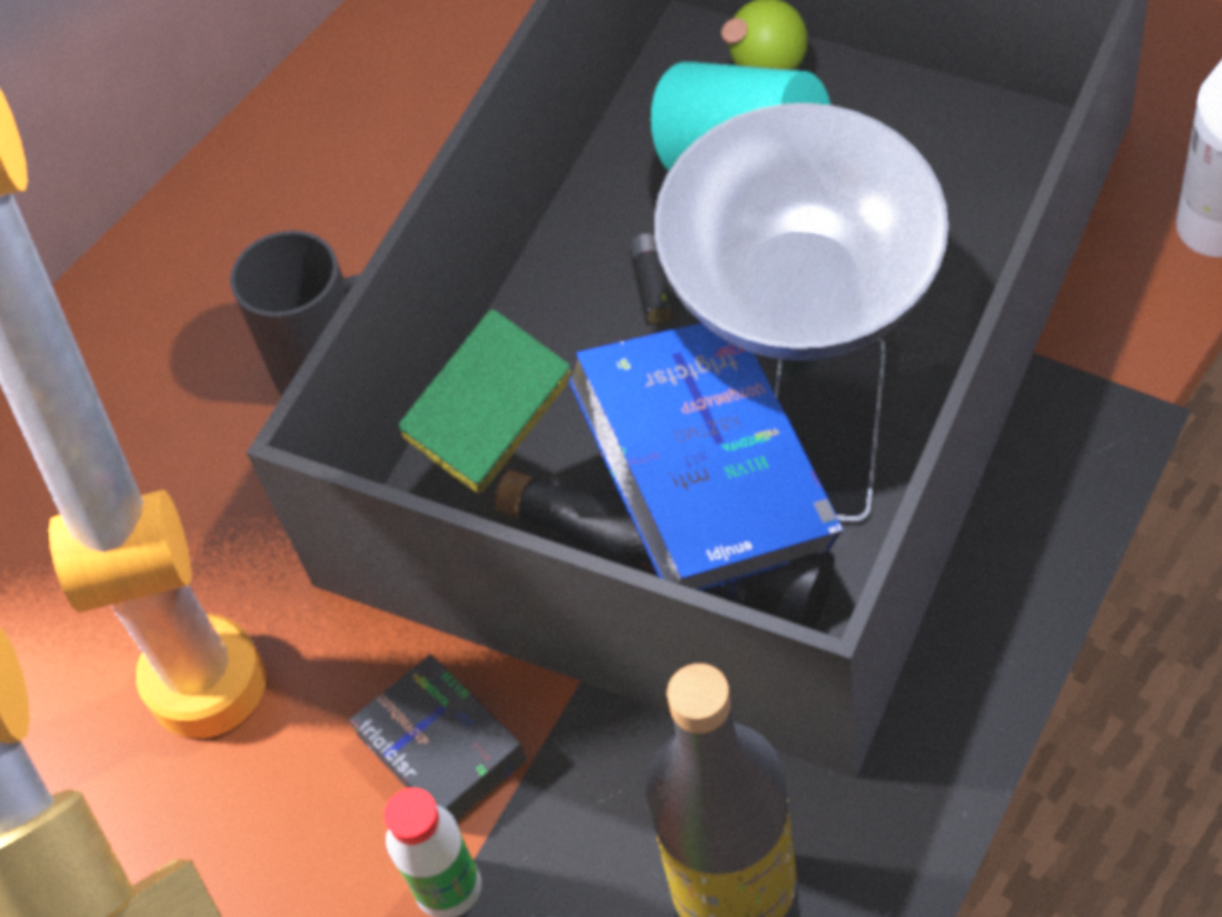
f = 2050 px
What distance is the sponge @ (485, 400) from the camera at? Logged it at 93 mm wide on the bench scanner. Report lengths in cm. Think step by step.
Real span = 9.3 cm (given)
Edge pixels: (444, 368), (527, 433)
Span in the image = √((527 − 444)² + (433 − 368)²) = 105 px
Distance from the camera = focal length × real span ÷ span in the image = 2050 × 9.3 ÷ 105 = 181.6 cm
